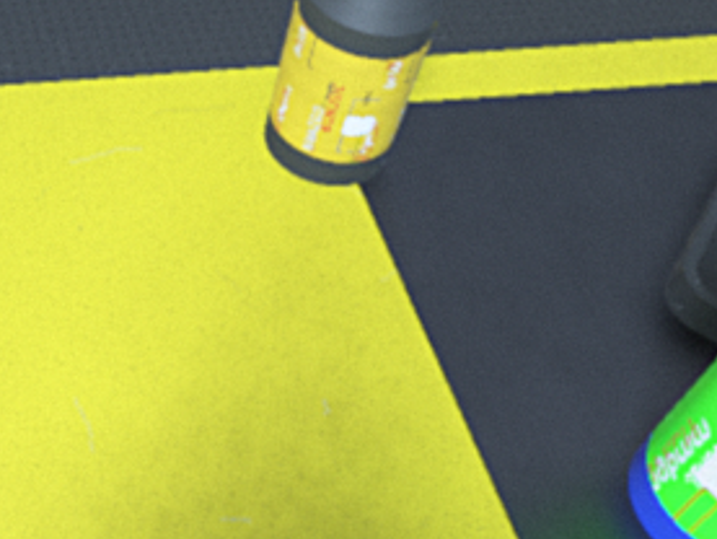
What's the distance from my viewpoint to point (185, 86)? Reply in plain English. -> About 51.3 cm.
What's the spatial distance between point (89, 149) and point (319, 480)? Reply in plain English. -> ~17.8 cm
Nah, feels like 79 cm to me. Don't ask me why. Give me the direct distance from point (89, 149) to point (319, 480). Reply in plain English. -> That's roughly 17.8 cm.
